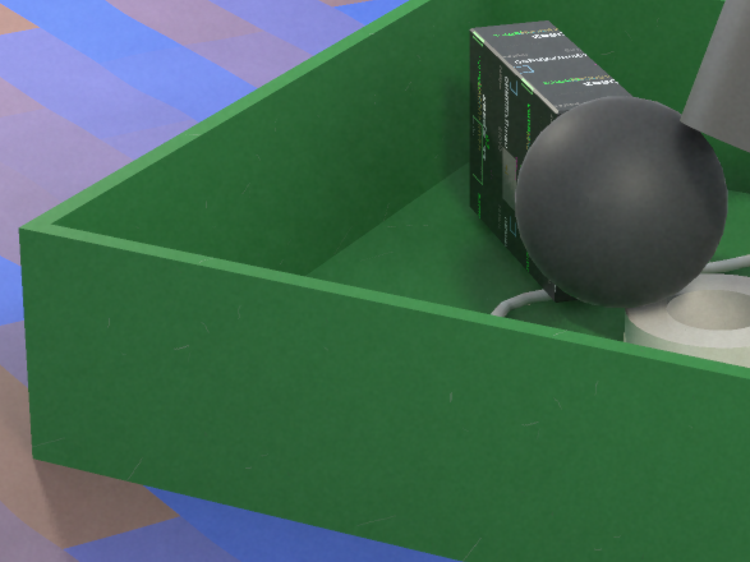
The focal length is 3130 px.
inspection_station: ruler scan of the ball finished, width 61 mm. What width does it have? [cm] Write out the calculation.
Actual size = 6.1 cm, as given
So the width is 6.1 cm.
